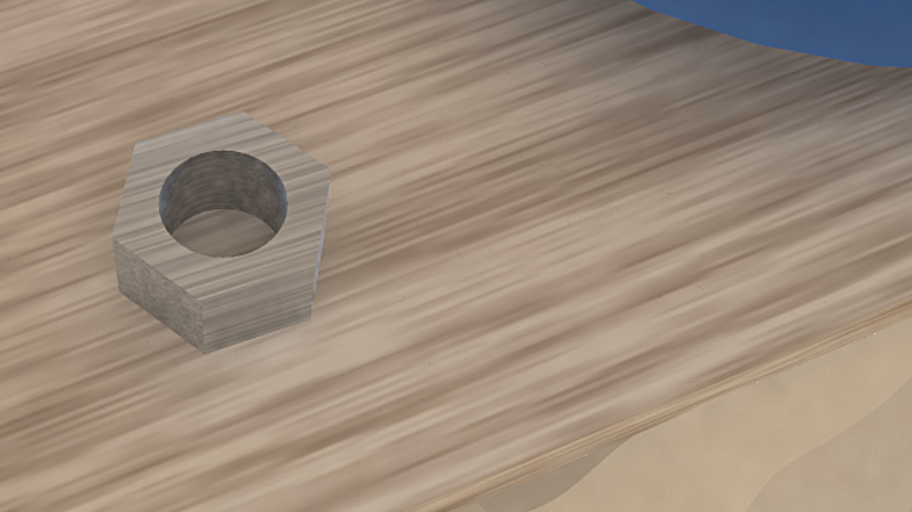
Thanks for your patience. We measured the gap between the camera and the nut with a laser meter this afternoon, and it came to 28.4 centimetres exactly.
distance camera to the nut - 28.4 centimetres
